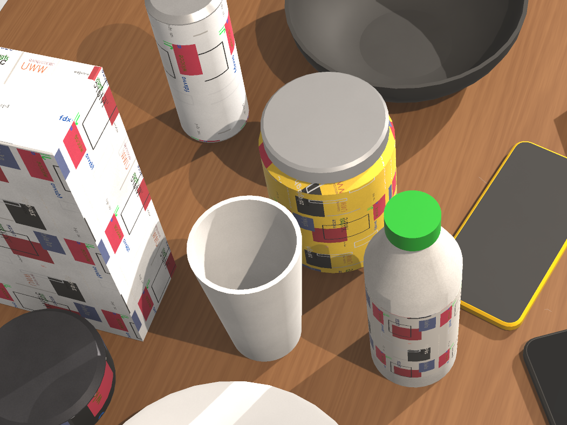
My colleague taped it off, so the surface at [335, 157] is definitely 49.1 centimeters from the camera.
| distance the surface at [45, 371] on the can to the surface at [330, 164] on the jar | 17.5 centimeters |
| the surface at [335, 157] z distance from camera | 49.1 centimeters |
